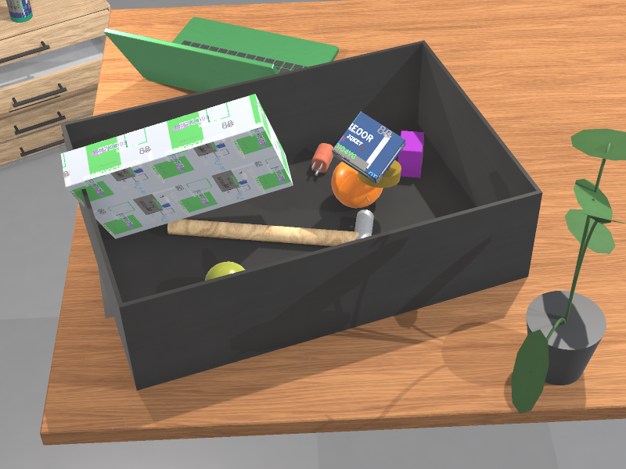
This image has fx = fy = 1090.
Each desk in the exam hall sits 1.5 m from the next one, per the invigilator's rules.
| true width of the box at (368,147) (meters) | 0.08 |
